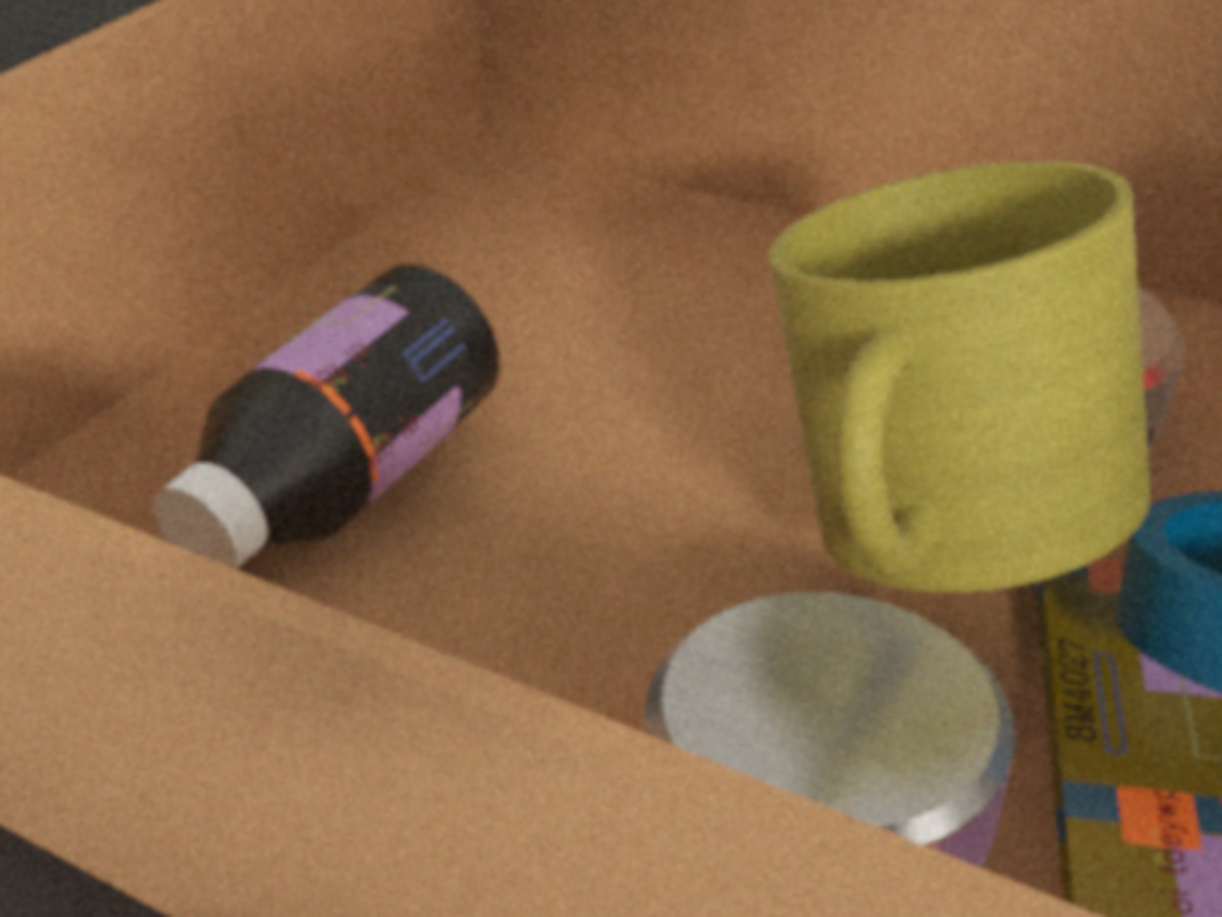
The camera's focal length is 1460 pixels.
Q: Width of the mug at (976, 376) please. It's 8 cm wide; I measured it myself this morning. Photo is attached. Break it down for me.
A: Actual span ≈ 8.0 cm (from the question)
There's nothing to calculate: the width is 8.0 cm.
